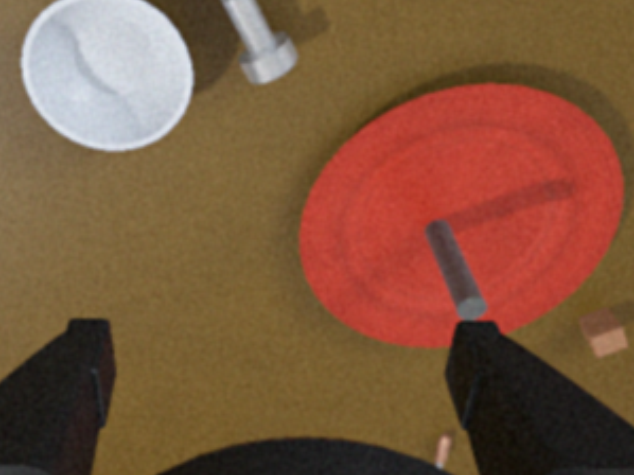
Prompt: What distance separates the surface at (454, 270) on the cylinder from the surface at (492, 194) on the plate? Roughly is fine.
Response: 7 centimeters

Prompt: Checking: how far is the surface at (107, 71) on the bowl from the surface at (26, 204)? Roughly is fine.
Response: 11 centimeters

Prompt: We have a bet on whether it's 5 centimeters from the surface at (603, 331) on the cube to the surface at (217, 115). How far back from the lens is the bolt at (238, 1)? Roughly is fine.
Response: 35 centimeters

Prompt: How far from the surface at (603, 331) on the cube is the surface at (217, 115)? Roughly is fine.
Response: 32 centimeters

